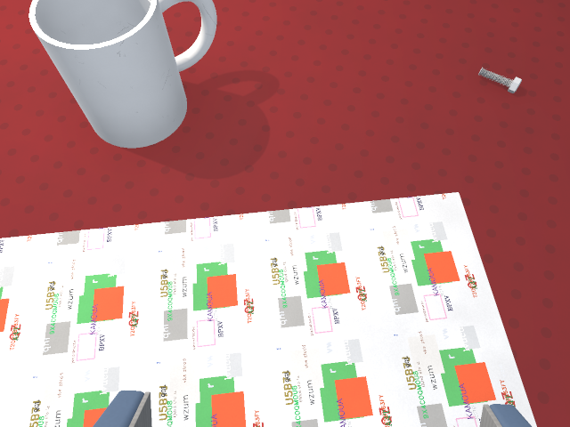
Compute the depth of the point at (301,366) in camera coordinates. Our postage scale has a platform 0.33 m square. Approx. 0.234 m.
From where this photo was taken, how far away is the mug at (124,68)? Approx. 0.239 m.
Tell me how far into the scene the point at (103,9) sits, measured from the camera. Approx. 0.274 m.
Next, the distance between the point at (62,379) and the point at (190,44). Approx. 0.243 m.
